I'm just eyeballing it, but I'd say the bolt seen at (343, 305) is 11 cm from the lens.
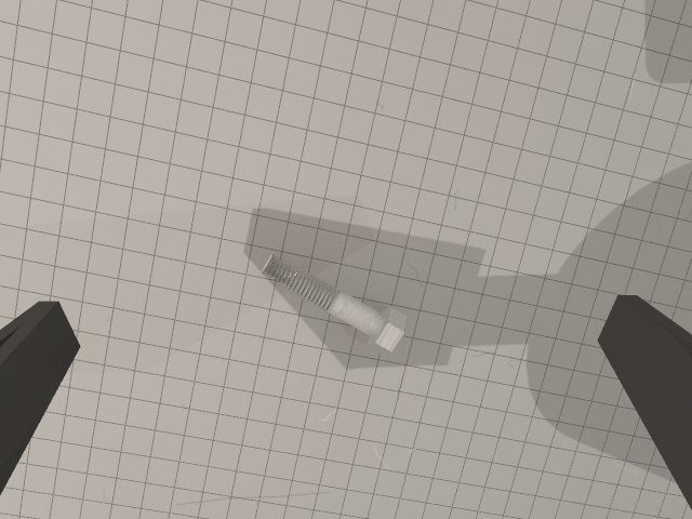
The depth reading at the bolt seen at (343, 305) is 14 cm.
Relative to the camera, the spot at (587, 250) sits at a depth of 15 cm.
